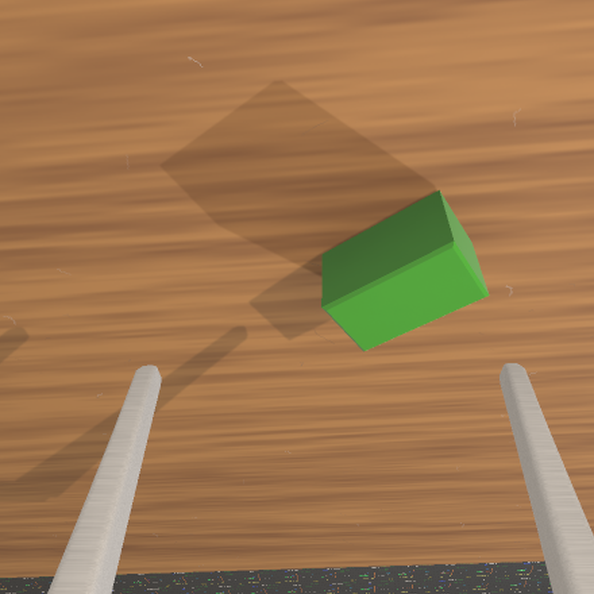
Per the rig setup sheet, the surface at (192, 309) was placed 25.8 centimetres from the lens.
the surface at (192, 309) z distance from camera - 25.8 centimetres.
